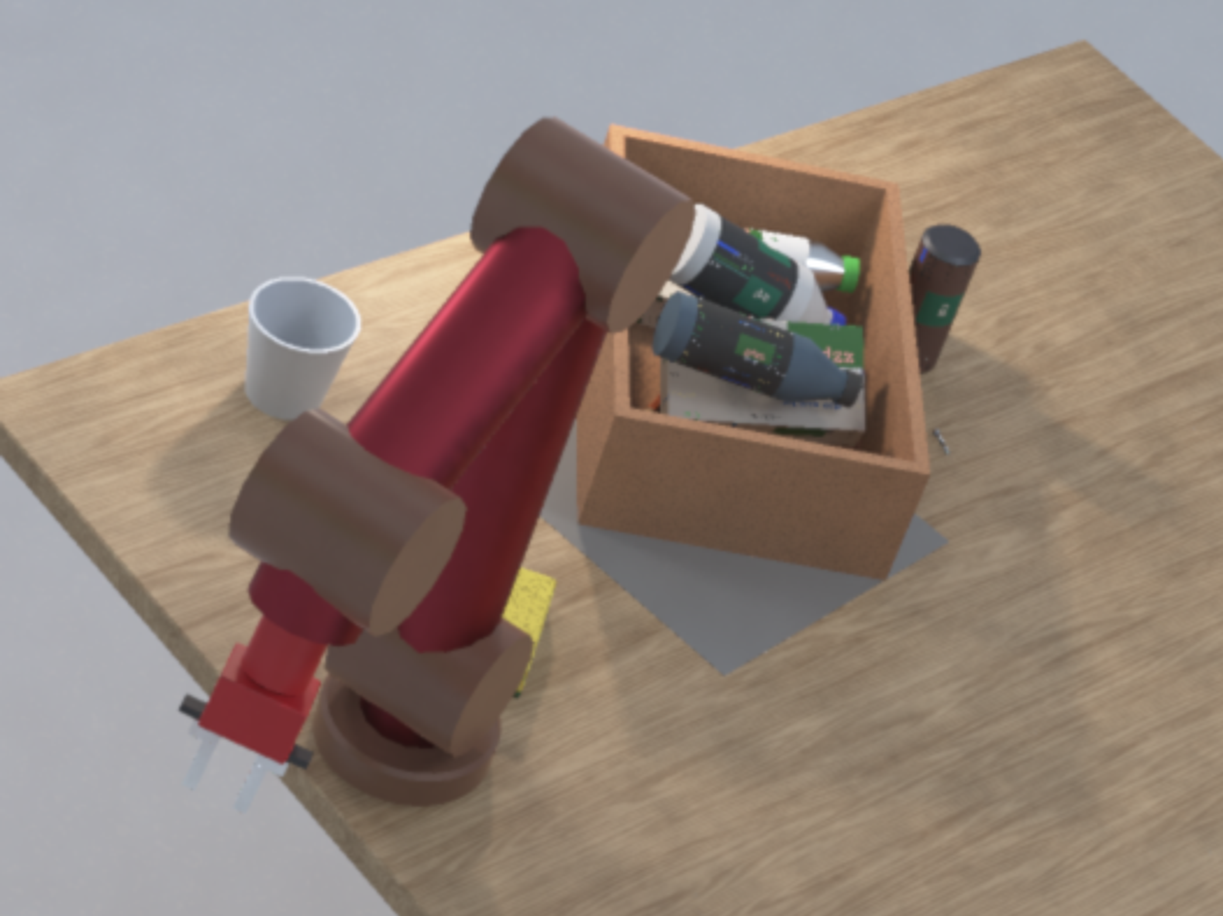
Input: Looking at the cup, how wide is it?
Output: It's about 8 cm across.
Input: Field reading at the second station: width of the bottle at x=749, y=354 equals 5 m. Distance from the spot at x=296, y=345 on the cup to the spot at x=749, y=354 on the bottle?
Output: My estimate is 37 cm.
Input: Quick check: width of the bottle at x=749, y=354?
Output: Roughly 5 cm. The 5 m figure must have the wrong number or unit.
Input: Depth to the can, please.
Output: Around 333 cm.
